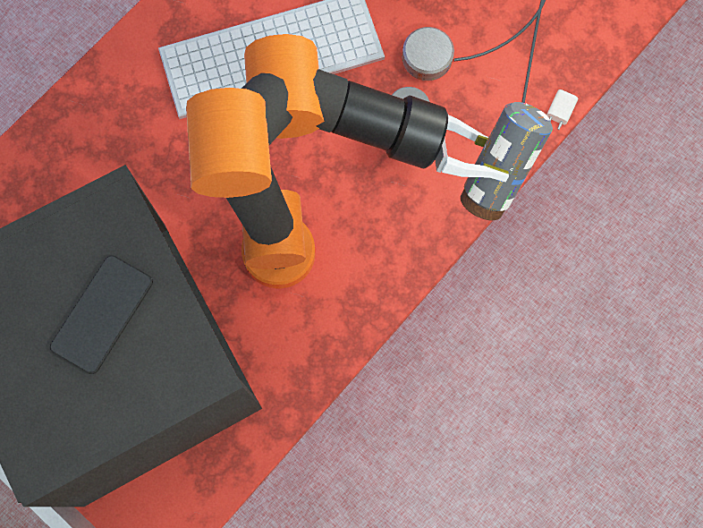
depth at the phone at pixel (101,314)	1.26 m
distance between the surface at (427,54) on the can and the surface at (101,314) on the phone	0.71 m
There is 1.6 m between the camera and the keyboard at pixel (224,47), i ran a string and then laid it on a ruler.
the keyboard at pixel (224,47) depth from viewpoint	1.6 m
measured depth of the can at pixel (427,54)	1.58 m
